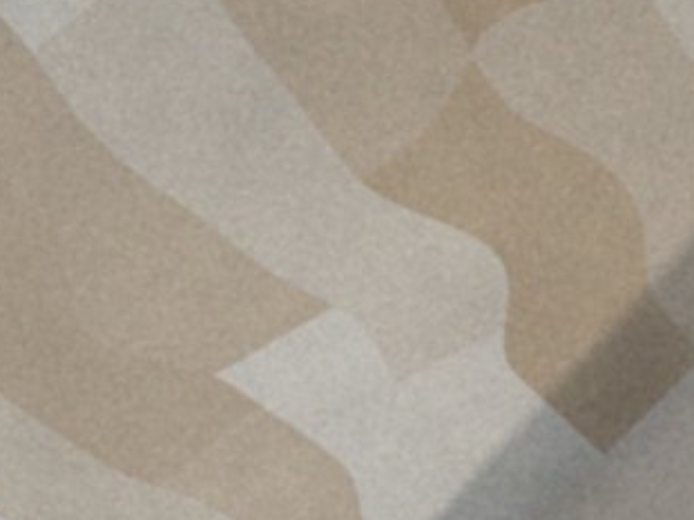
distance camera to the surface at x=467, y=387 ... 18.7 centimetres
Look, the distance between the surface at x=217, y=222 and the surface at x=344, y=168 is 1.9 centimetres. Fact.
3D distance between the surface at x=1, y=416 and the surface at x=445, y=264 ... 7.3 centimetres
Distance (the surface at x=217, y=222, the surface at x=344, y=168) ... 1.9 centimetres
